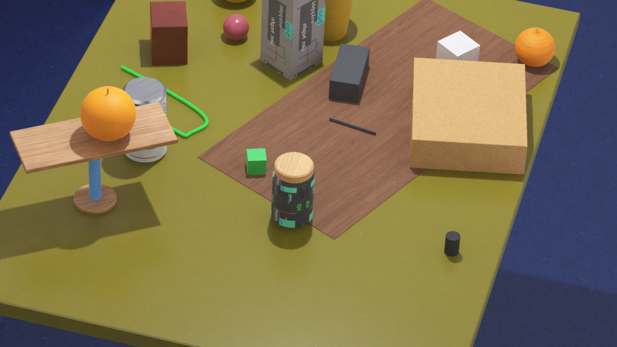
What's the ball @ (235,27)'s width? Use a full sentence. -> The width across the ball @ (235,27) works out to 4 centimetres.
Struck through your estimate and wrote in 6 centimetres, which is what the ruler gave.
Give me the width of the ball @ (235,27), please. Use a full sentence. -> The ball @ (235,27) has a width of 6 centimetres.
